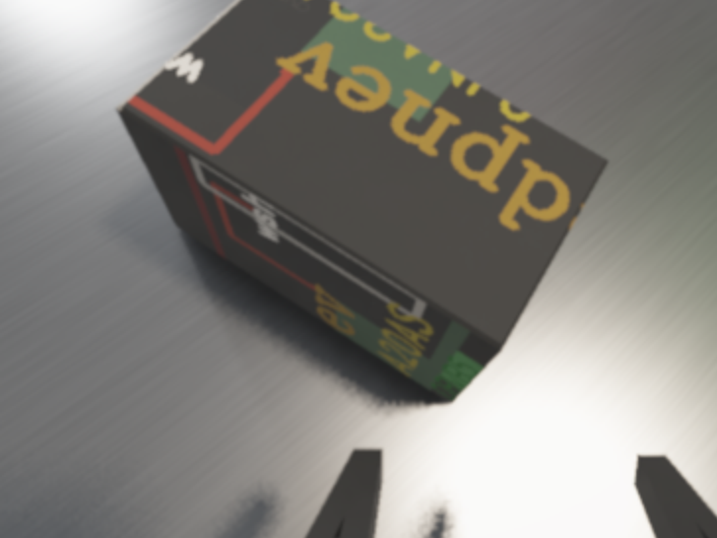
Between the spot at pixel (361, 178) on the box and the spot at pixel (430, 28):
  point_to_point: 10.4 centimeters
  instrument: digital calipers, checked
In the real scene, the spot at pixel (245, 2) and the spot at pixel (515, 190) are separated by 6.8 centimeters, point to point.
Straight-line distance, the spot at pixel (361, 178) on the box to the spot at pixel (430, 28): 10.4 centimeters.
